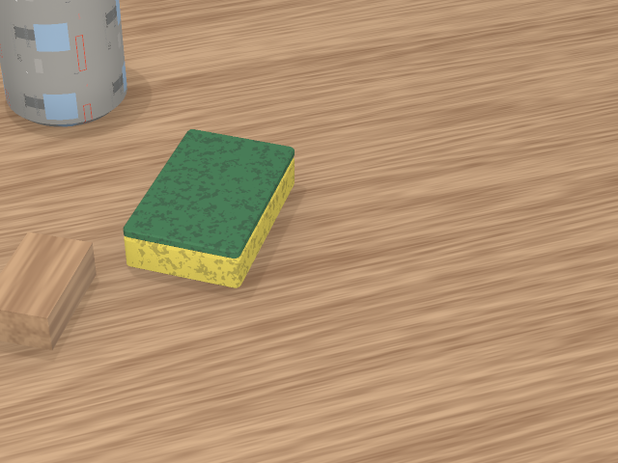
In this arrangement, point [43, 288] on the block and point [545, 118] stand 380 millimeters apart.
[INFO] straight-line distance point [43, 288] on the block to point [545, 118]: 380 millimeters
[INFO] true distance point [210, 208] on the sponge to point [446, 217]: 152 millimeters
